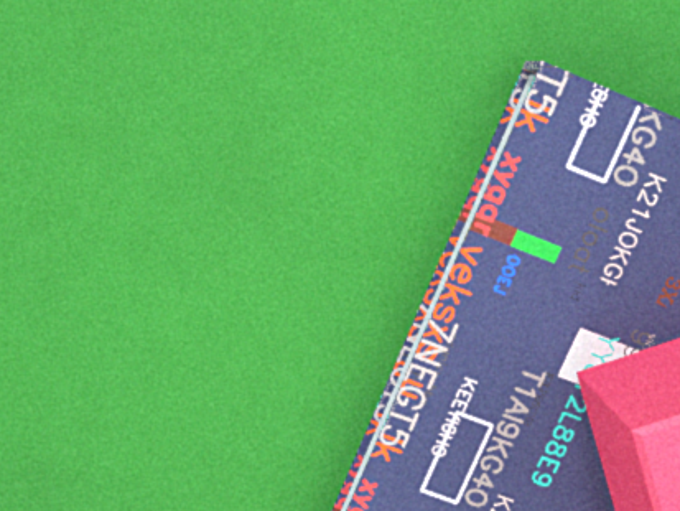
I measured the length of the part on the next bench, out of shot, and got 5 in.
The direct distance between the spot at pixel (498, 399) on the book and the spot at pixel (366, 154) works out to 2.6 in.
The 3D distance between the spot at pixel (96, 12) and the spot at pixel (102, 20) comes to 0.1 in.
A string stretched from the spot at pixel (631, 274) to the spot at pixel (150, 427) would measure 4.7 in.
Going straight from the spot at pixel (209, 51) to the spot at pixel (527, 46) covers 2.9 in.
